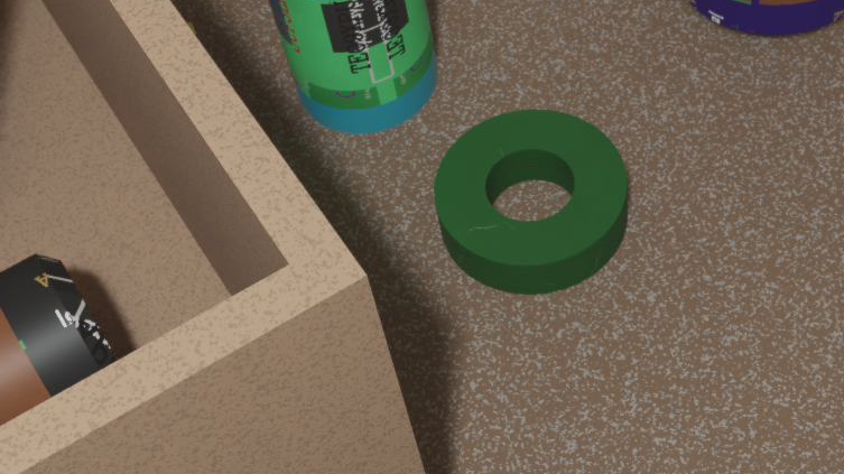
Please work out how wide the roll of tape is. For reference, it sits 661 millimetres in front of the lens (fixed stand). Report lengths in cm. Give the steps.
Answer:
Depth = 66.1 cm (your figure)
Edges: (437, 212), (627, 191)
Size in the image = sqrt((627 - 437)^2 + (212 - 191)^2) = 191 px
Focal length ≈ 1530 px
Real size = depth * size in the image / focal length = 66.1 * 191 / 1530 = 8.3 cm
